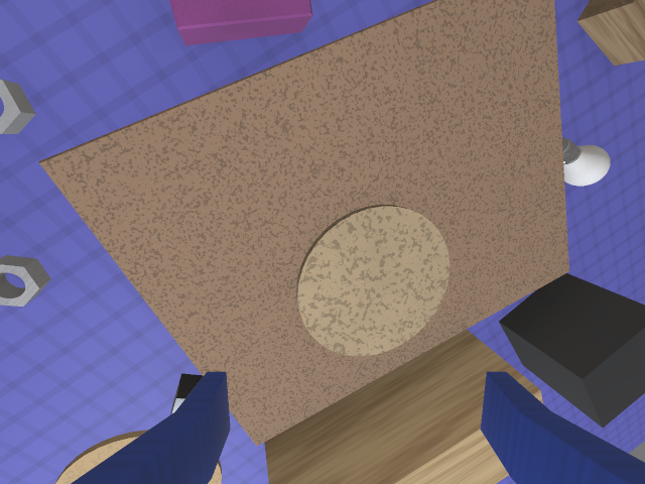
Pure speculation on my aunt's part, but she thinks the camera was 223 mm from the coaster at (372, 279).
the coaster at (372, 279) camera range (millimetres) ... 165
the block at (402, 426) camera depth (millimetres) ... 169
